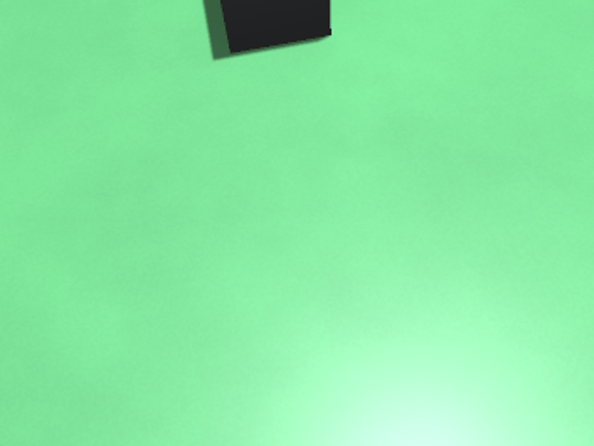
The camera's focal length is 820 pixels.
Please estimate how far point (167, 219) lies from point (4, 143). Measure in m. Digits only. 0.05
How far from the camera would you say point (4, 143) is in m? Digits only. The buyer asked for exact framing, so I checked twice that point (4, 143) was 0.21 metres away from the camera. 0.21
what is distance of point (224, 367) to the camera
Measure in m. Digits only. 0.17
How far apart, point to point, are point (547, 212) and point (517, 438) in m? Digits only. 0.05
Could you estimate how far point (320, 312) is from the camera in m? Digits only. 0.18
